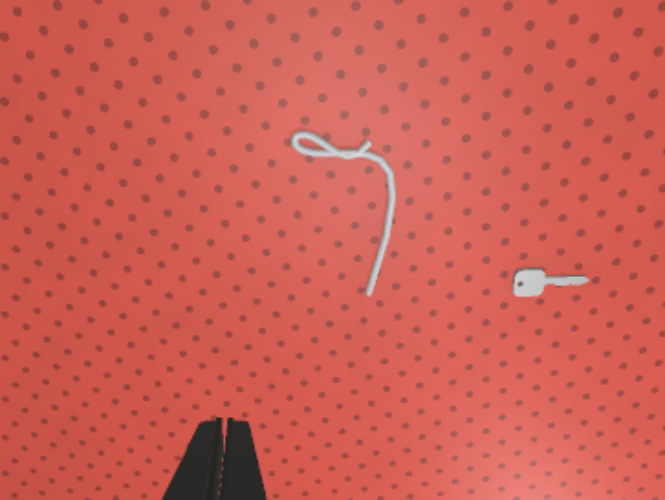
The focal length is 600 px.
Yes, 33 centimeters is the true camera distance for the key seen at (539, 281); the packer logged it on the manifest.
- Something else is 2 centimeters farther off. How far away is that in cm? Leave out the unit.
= 35
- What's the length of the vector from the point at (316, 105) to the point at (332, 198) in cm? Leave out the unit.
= 4.8
